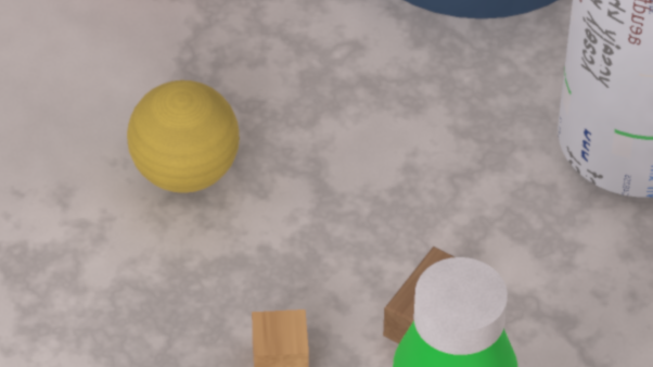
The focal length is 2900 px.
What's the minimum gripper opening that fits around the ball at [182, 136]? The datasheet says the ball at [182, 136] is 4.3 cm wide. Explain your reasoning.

Real size = 4.3 cm, as given
So the width is 4.3 cm.
